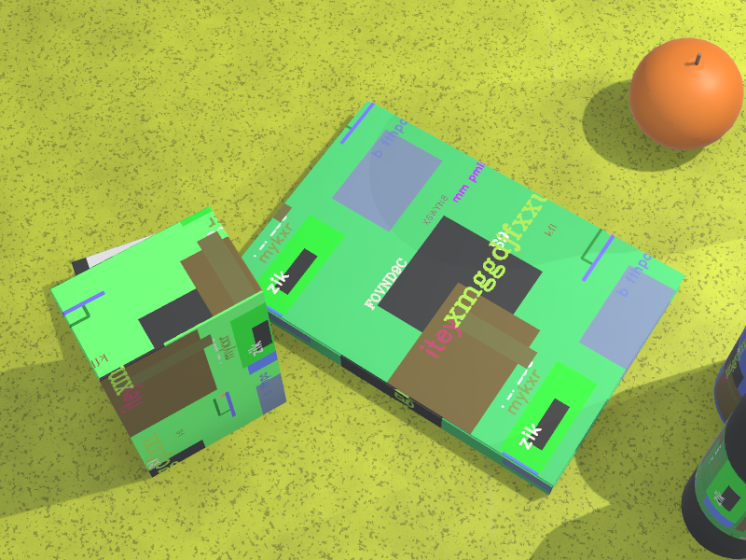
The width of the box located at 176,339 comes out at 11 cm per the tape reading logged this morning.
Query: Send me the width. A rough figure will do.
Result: 11 cm
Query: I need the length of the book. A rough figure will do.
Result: 29 cm
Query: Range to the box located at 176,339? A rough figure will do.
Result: 78 cm
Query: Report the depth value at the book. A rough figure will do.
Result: 97 cm
